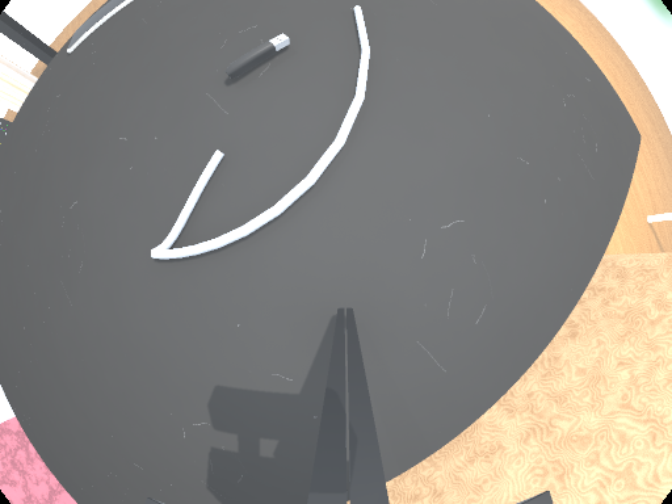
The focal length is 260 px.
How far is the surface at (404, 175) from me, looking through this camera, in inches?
The depth is 5.3 inches.
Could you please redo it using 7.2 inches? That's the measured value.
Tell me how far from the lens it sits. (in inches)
7.2 inches, as you mentioned.
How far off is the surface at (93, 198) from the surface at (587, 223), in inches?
I get 21.1 inches.
